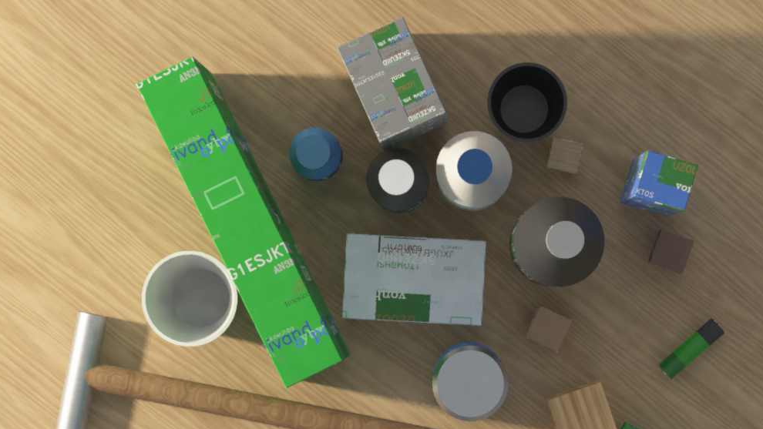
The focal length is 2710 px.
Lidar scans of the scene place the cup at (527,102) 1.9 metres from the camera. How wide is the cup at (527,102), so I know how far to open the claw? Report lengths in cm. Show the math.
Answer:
Distance = 190.0 cm (from the question)
Opposite edges: (487, 102), (566, 102)
Size in the image = 566 − 487 = 79 px
Physical size = distance × size in the image / focal length = 190.0 × 79 / 2710 = 5.5 cm
